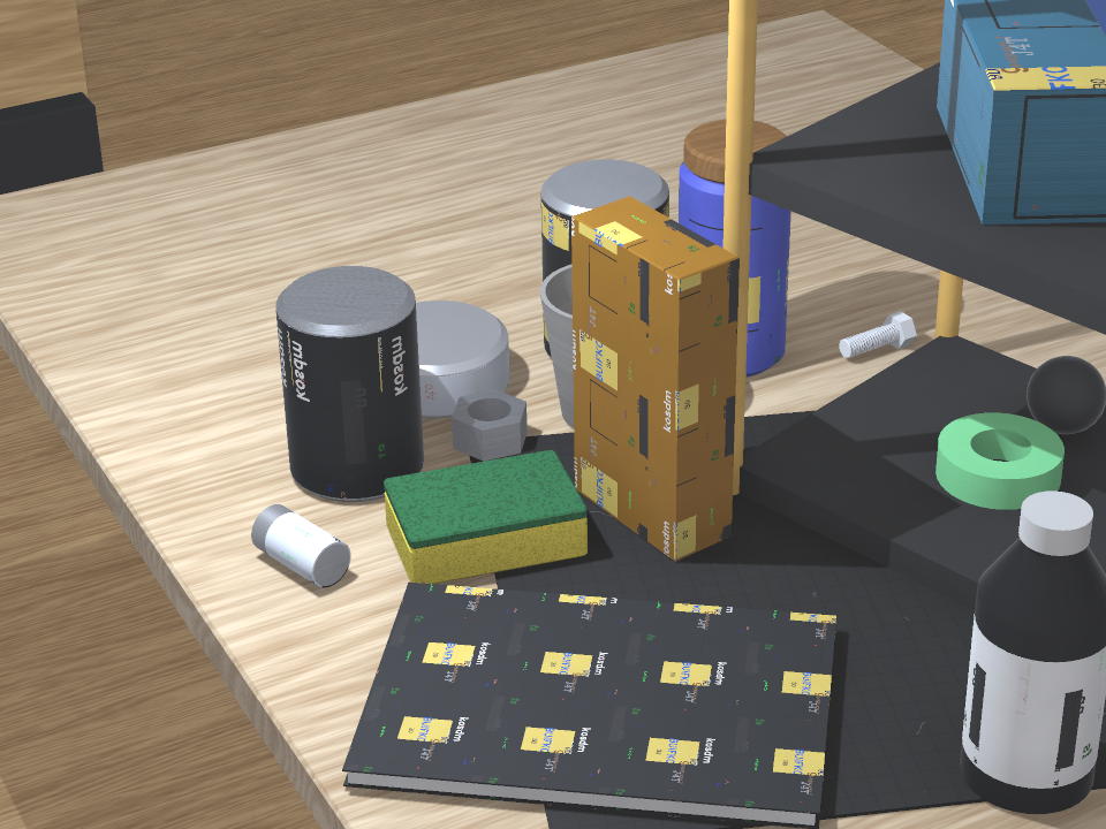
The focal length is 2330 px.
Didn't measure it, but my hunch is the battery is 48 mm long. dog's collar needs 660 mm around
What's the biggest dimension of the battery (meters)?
0.056
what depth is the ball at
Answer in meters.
1.248
